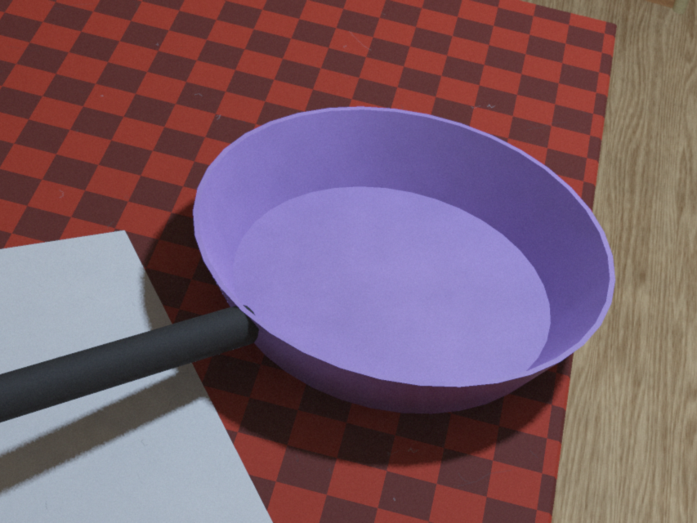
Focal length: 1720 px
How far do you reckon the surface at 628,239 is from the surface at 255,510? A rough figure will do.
About 55 in apart.
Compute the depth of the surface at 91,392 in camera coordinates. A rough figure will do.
Maybe 32 in.
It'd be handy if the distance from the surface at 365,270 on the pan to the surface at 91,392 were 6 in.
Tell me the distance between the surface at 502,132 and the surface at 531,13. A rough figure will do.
About 6 in.
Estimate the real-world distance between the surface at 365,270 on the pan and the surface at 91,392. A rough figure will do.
About 9 in, straight-line.
